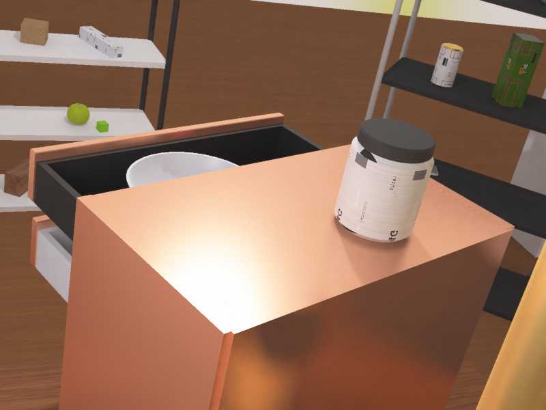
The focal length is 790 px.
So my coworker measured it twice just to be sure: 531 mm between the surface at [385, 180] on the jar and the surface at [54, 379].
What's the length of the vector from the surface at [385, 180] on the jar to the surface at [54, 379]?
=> 531 mm
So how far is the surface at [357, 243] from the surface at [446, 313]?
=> approx. 159 mm
